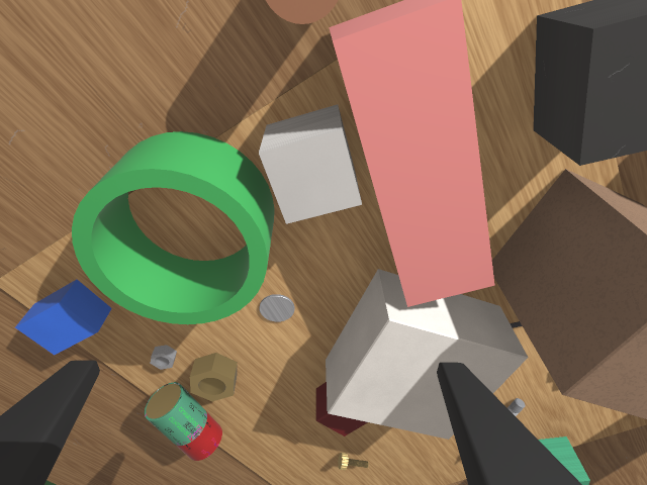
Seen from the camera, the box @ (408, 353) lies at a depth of 25 cm.
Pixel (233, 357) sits 31.8 cm from the camera.
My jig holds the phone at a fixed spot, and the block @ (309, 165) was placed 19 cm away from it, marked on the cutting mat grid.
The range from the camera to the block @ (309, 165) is 19 cm.
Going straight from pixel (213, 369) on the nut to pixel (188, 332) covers 3.2 cm.
